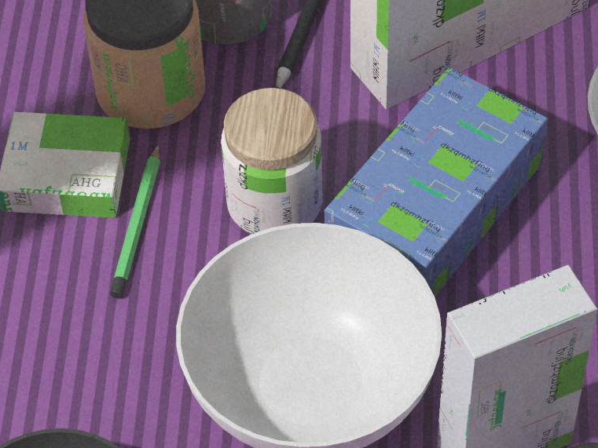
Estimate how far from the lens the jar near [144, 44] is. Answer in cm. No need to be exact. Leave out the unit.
139

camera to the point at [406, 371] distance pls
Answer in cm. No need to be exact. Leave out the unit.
131

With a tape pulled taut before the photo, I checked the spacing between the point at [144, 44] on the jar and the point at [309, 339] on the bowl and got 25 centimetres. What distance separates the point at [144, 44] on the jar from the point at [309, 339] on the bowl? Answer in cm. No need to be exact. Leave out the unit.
25

